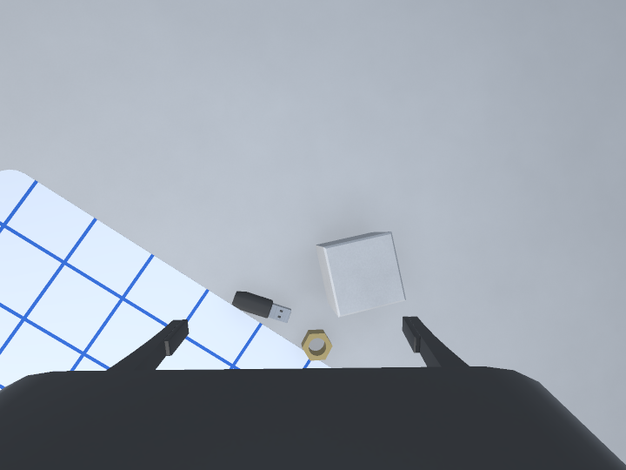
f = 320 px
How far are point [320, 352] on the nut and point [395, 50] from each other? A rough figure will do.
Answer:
20 cm
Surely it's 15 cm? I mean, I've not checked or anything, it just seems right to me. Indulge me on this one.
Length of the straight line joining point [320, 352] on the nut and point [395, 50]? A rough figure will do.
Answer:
20 cm
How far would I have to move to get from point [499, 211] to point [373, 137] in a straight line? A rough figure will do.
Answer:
10 cm
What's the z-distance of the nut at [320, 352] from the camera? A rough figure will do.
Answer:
20 cm
